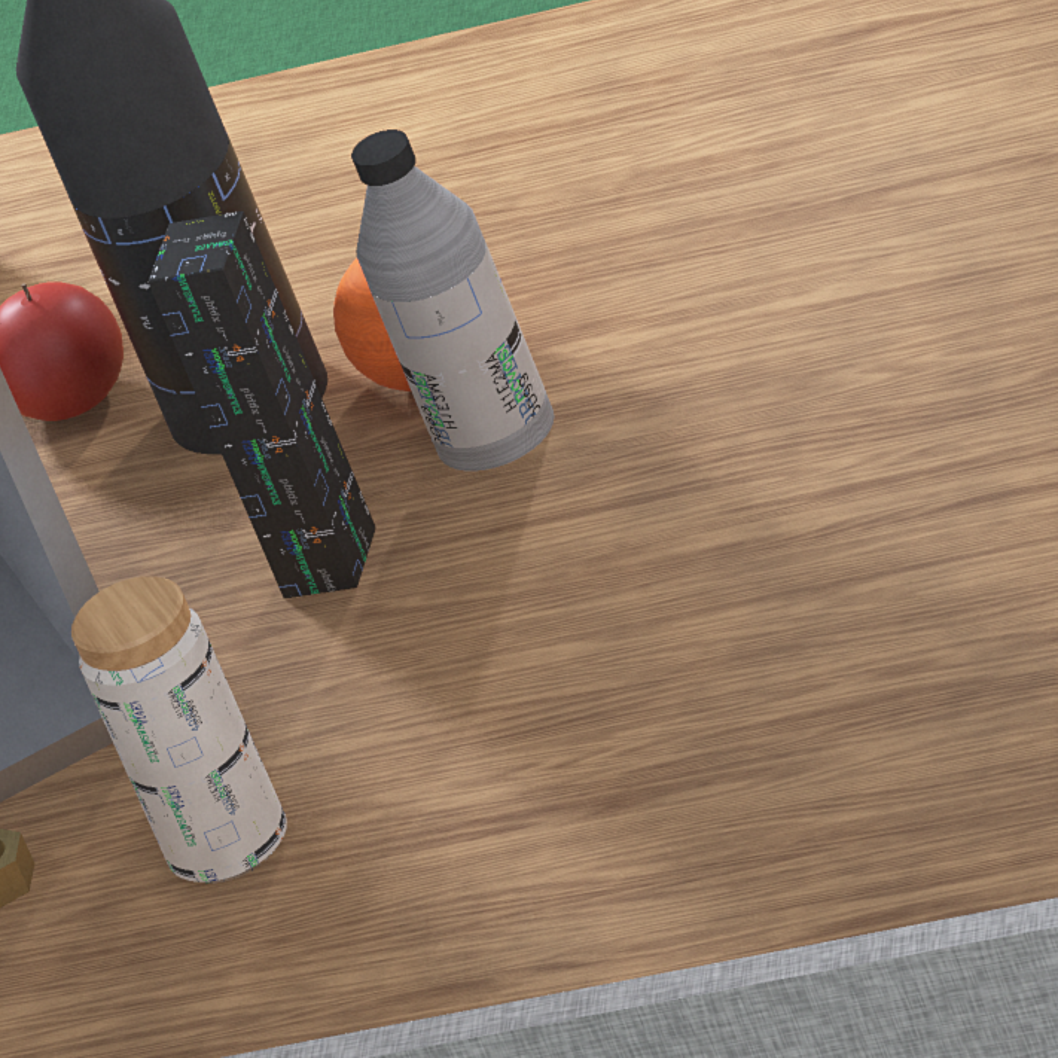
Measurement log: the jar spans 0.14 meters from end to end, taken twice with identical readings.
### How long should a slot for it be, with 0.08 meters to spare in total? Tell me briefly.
It works out to 0.22 meters.

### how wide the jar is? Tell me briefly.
The jar has a width of 0.05 meters.

